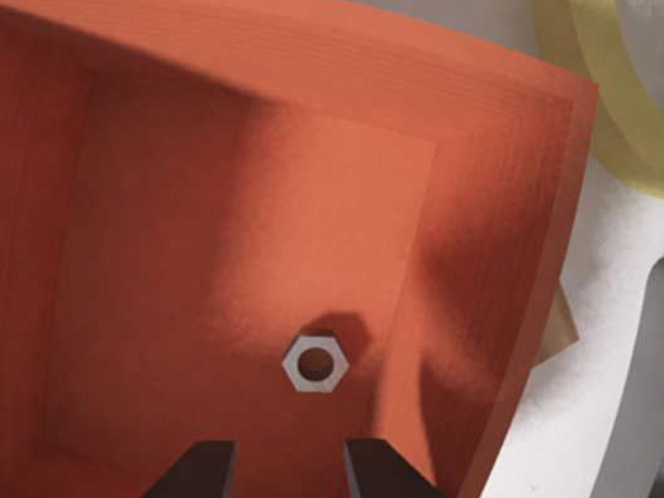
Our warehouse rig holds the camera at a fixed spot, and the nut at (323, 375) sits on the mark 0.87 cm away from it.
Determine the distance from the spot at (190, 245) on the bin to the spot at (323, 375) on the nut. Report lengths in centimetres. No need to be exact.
5 cm
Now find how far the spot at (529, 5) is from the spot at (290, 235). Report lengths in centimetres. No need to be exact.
10 cm
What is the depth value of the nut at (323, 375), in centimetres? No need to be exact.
0.87 cm can't be right. It looks like about 14 cm.
